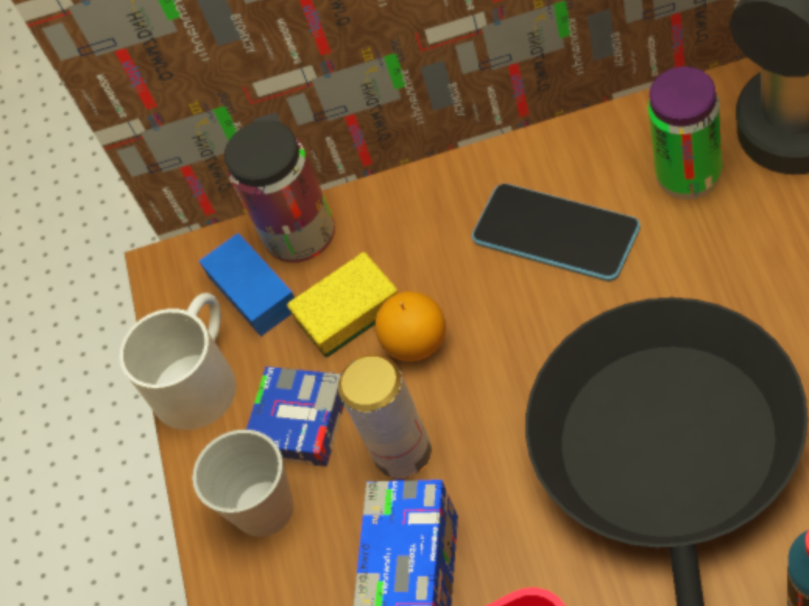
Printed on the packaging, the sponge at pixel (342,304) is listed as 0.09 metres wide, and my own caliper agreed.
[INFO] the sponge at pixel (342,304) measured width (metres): 0.09
